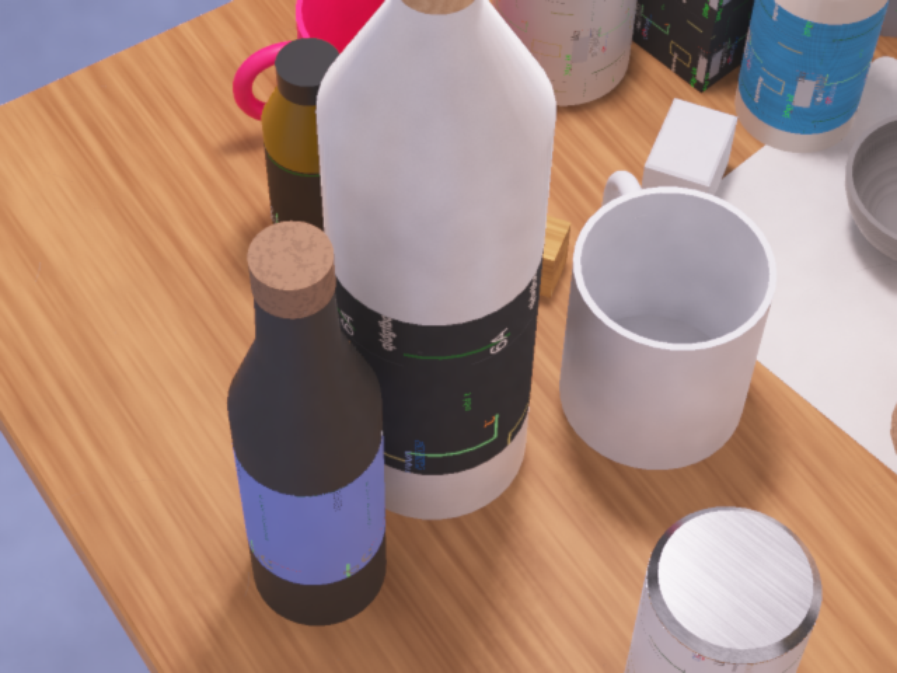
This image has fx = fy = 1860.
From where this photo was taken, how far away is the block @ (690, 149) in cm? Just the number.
92.6
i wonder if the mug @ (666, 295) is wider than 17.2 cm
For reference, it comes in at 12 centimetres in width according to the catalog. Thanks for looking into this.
Nope.
